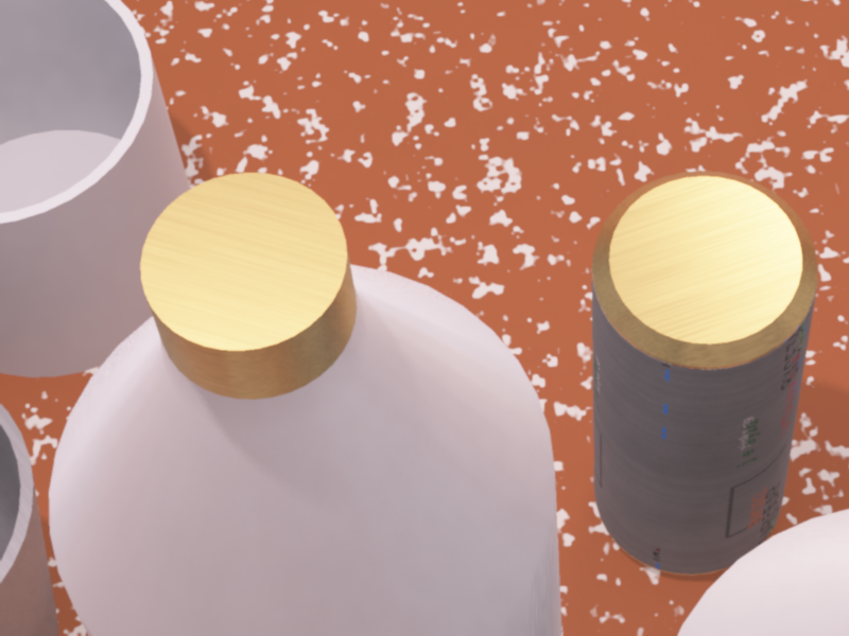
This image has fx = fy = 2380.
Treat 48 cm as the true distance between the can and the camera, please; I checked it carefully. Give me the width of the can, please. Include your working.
Depth ≈ 48.0 cm, as given
Edge pixels: (593, 373), (802, 373)
Span in the image = 802 − 593 = 209 px
Real span = depth × span in the image / focal length = 48.0 × 209 / 2380 = 4.2 cm
